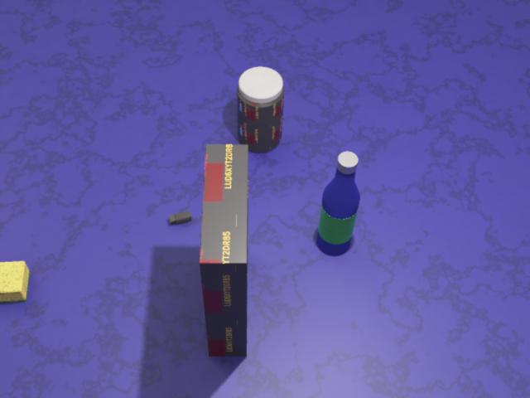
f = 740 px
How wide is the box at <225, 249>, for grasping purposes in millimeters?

59mm.

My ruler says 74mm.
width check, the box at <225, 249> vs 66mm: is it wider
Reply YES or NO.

YES.

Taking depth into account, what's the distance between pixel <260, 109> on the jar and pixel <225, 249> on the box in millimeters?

532mm.

